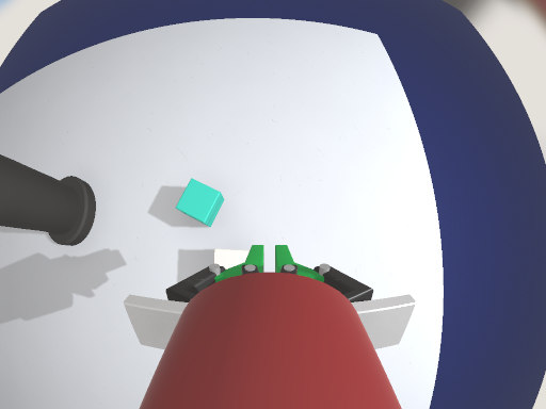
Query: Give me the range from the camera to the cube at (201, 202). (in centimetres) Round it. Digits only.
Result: 21
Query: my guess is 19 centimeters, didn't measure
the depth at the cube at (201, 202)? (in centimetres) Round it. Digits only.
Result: 21
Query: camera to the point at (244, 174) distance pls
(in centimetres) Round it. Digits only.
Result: 25
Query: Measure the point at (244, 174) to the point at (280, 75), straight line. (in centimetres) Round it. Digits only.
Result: 16
